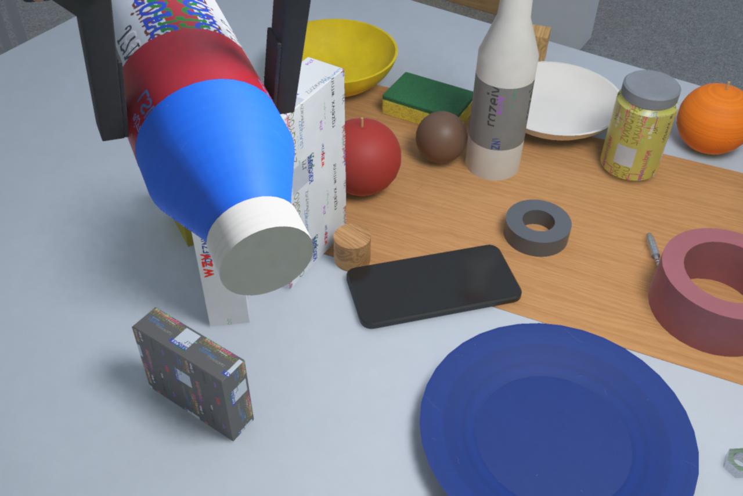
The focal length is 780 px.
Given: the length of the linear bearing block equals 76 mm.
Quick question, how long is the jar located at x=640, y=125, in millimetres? 116
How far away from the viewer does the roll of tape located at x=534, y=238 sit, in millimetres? 756
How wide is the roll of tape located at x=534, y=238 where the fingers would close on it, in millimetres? 63
